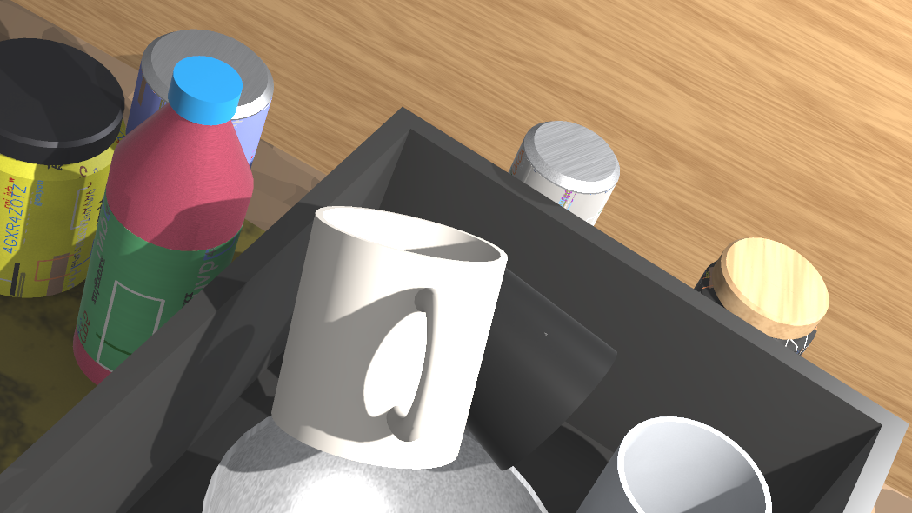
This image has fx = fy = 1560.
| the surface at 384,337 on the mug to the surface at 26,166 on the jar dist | 21.8 cm |
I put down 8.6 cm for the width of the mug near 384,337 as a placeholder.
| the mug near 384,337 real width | 8 cm |
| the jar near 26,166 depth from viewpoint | 72.5 cm |
